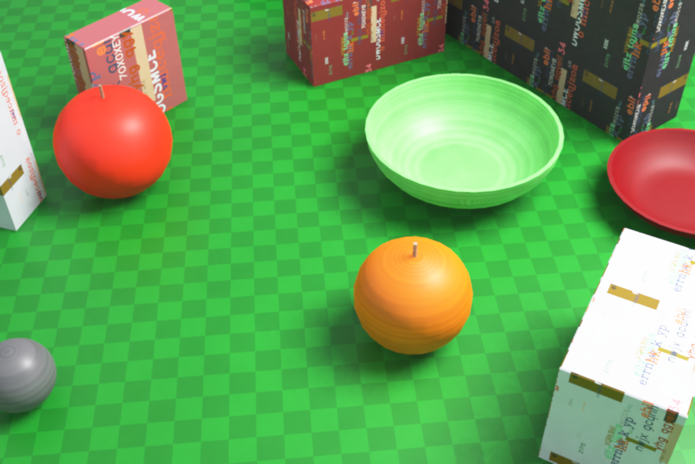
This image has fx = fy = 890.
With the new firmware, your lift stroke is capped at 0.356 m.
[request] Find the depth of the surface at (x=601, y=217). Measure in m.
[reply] 0.636 m.
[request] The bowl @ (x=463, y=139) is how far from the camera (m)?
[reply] 0.697 m.
